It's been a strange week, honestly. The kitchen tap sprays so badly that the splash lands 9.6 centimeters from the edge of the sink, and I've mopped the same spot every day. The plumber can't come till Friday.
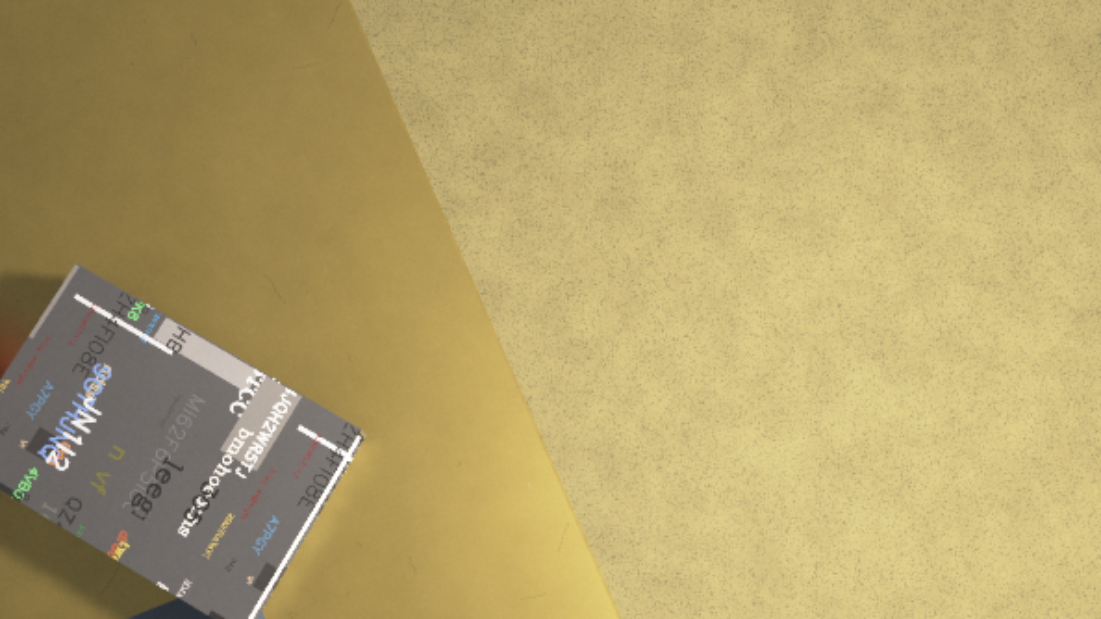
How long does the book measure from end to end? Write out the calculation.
Depth: about 55.2 cm
Endpoints: (13, 359), (305, 535)
Apparent size = sqrt((305 - 13)^2 + (535 - 359)^2) = 341 px
Focal length: about 1030 px
Physical size = depth * apparent size / focal length = 55.2 * 341 / 1030 = 18.3 cm
